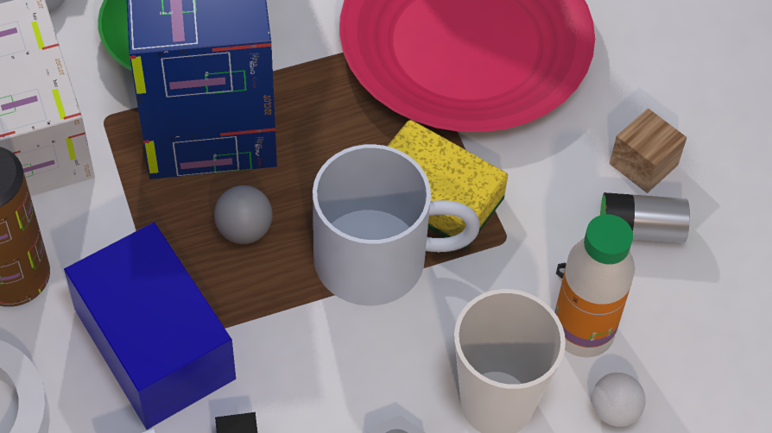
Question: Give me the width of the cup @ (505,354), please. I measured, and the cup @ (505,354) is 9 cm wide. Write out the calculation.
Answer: True span ≈ 9.0 cm (your figure)
No estimate is needed, so the answer is 9.0 cm.
